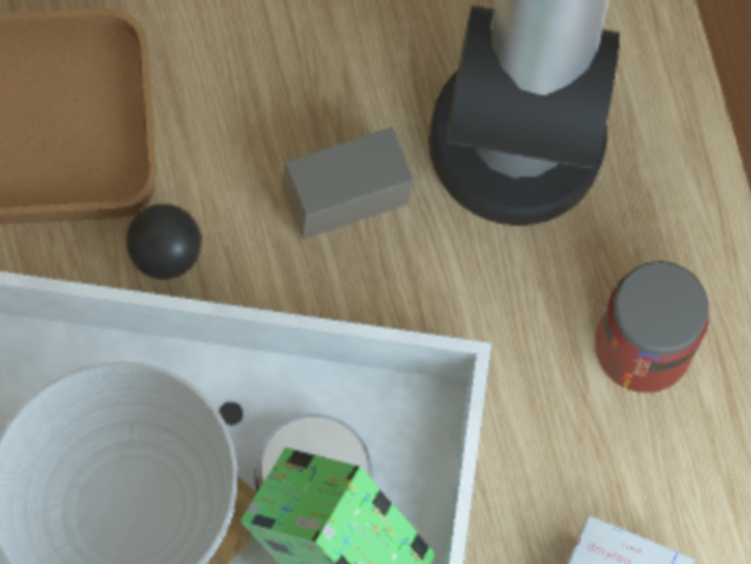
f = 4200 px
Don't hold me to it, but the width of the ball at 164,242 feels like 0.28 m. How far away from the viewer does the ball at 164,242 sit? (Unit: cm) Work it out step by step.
Real size ≈ 5.5 cm
Opposite edges: (125, 241), (201, 241)
Size in pixels = 201 − 125 = 76 px
Distance from the camera = focal length × real size / size in pixels = 4200 × 5.5 / 76 = 303.9 cm
